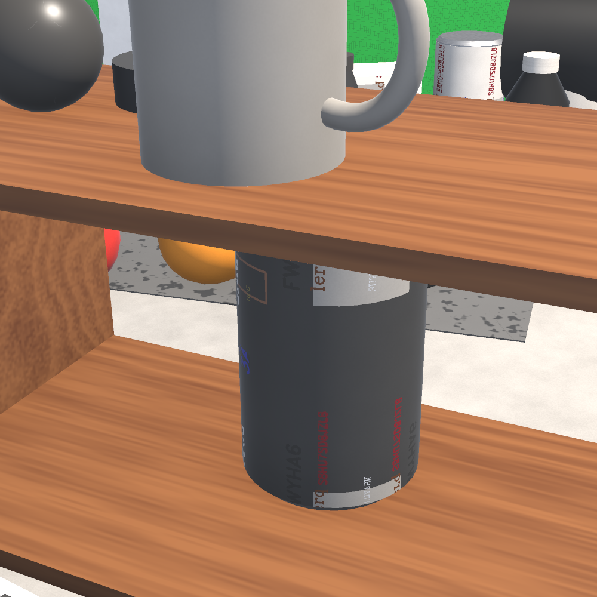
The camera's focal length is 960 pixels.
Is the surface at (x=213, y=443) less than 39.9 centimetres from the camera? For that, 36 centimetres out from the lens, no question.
yes

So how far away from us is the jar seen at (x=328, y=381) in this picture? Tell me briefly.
The jar seen at (x=328, y=381) is at a depth of 29.7 centimetres.

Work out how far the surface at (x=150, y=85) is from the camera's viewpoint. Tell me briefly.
The surface at (x=150, y=85) is at a depth of 24.2 centimetres.

